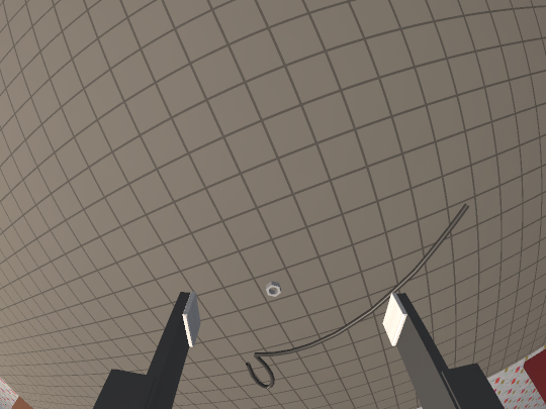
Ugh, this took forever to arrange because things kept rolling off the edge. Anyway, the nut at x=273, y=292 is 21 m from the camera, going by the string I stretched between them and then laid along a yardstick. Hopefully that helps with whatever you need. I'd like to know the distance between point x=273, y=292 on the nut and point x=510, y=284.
Approximately 21.9 cm

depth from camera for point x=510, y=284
Approximately 20.6 cm

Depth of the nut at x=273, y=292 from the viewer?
Roughly 20.7 cm. The 21 m figure must have the wrong number or unit.

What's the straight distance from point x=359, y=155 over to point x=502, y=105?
Approximately 11.2 cm

